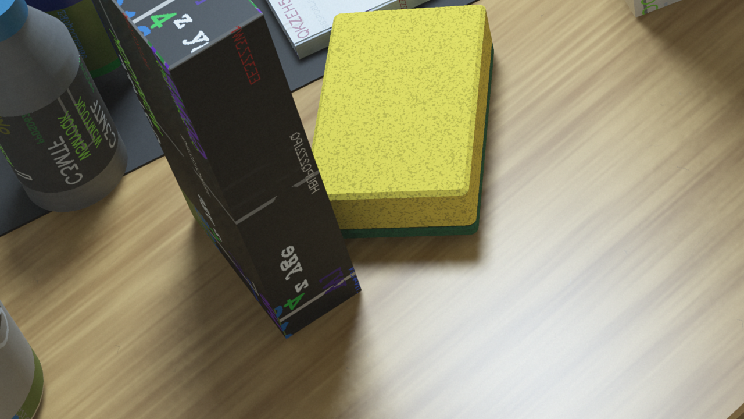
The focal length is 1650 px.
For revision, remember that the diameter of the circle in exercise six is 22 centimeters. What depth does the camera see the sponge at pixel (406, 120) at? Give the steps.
Real size ≈ 7.7 cm
Edge pixels: (317, 113), (486, 128)
Apparent size = √((486 − 317)² + (128 − 113)²) = 170 px
Depth = focal length × real size ÷ apparent size = 1650 × 7.7 ÷ 170 = 74.7 cm
